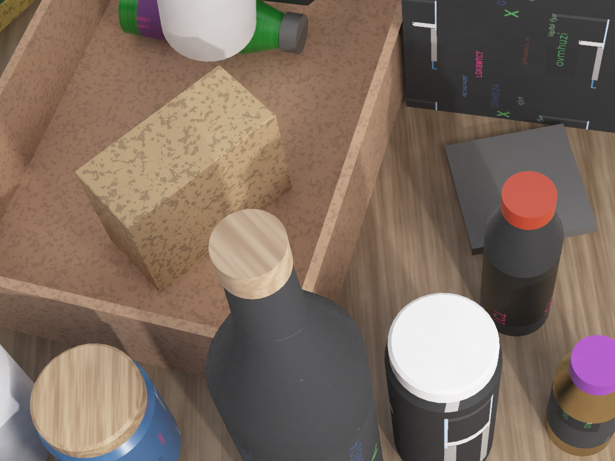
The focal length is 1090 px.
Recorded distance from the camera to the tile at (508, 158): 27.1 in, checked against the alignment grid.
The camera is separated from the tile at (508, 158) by 27.1 in.
